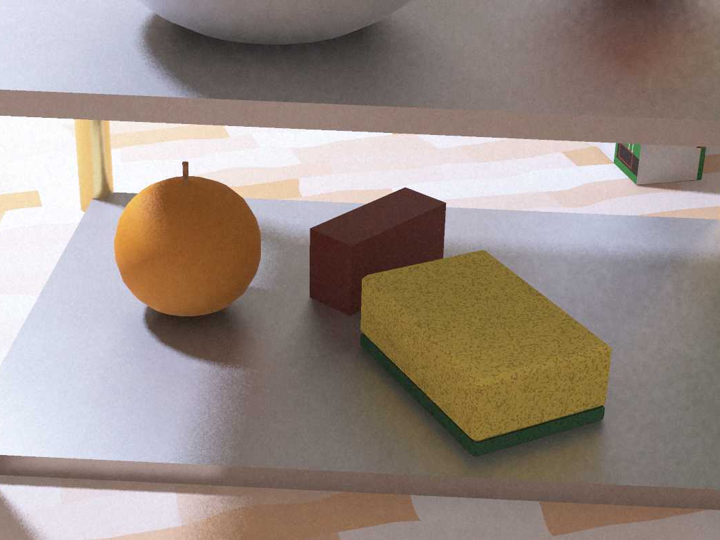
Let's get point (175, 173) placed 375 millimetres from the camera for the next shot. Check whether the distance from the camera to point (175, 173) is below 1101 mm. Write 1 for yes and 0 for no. 1
